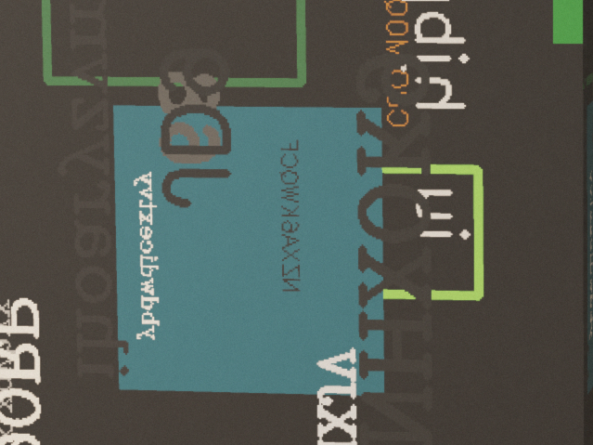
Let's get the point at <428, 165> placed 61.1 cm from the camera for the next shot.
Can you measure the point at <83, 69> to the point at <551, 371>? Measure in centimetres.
roughly 9.2 cm
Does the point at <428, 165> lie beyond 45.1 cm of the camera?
yes
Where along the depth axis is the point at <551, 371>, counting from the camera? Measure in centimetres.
roughly 57.3 cm
